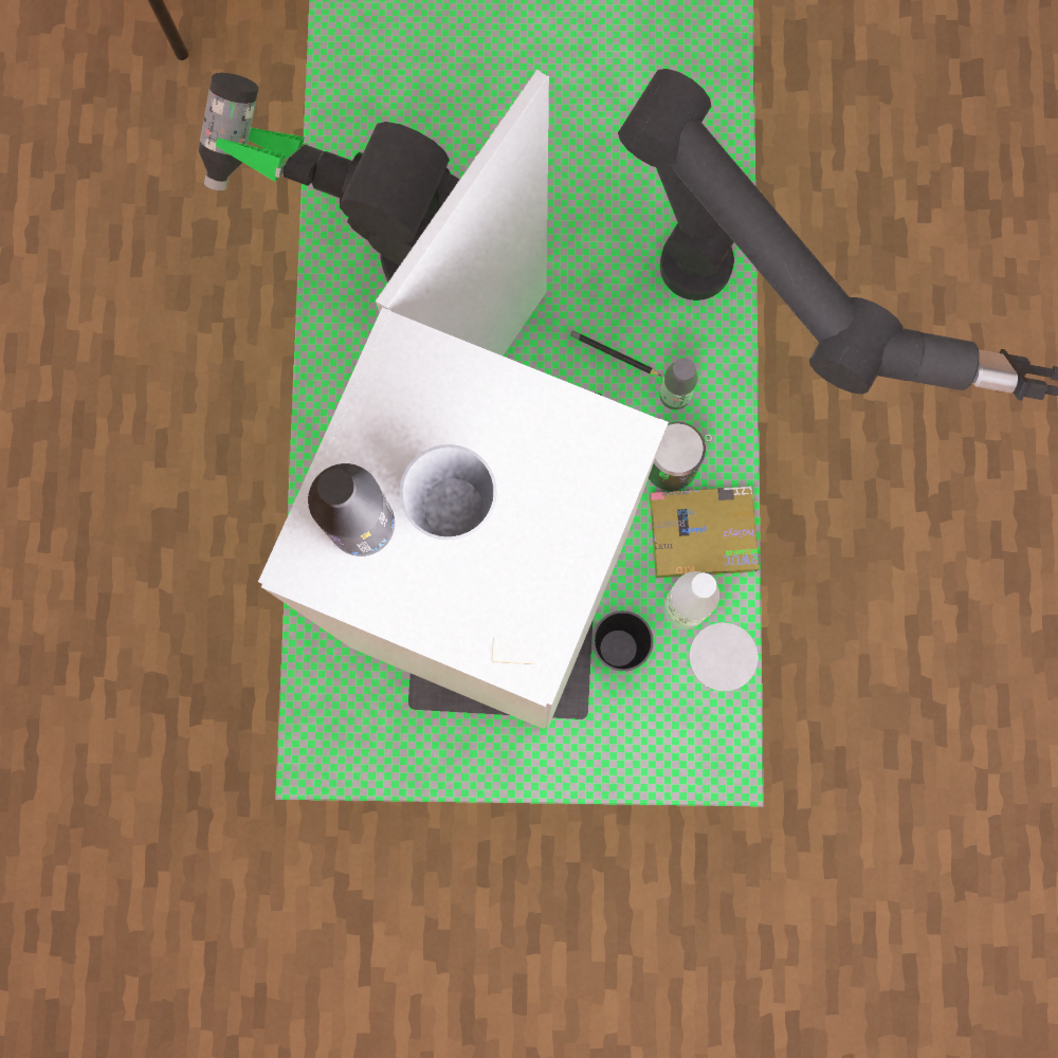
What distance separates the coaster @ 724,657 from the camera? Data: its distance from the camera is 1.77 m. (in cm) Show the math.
Distance: about 177.0 cm (your figure)
There's nothing to calculate: the depth is 177.0 cm.
